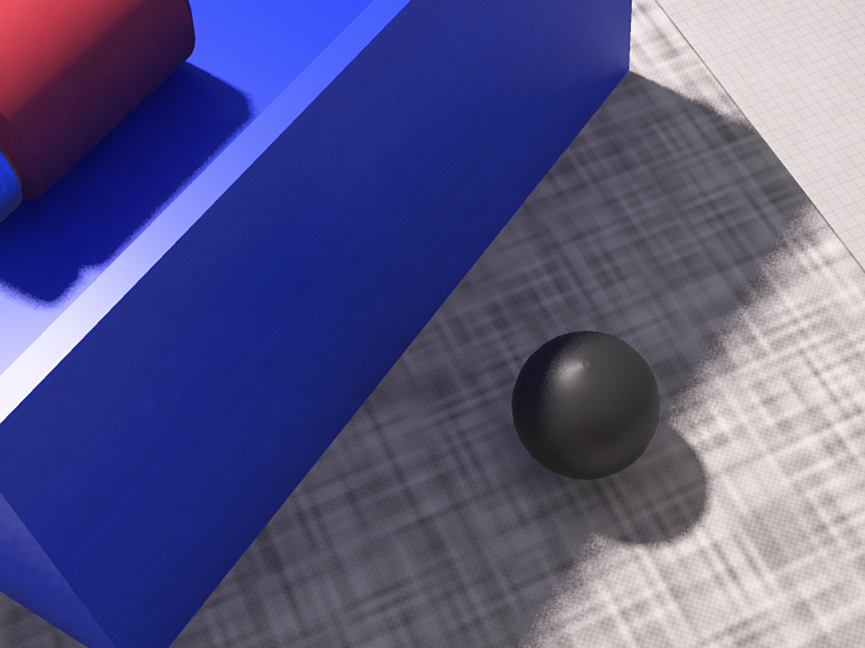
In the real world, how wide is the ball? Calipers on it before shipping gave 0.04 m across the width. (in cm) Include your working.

Actual span = 4.0 cm (given)
So the width is 4.0 cm.
